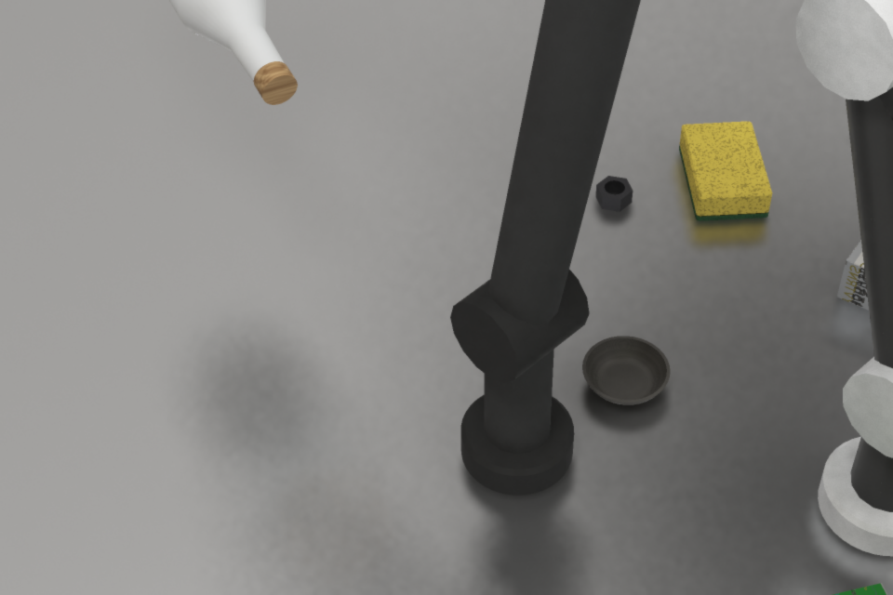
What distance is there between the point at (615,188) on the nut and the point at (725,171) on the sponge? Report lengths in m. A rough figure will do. About 0.1 meters.
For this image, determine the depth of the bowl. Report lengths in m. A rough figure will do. About 1.3 meters.
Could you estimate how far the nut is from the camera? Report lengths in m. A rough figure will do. About 1.5 meters.
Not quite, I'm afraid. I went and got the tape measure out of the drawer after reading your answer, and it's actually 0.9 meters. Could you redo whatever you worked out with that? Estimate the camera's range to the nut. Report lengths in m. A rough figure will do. 0.9 meters.
